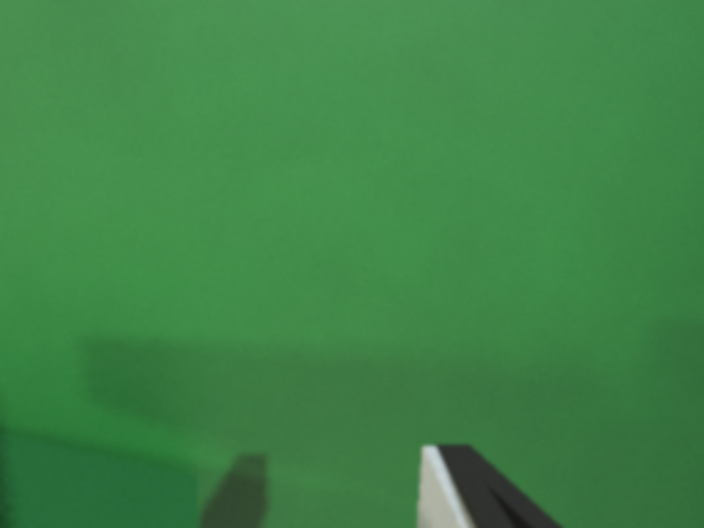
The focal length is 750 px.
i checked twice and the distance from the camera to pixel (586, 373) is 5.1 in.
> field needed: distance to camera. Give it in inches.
5.1
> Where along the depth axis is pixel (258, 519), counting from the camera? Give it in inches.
5
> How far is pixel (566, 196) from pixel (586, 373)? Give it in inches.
1.2
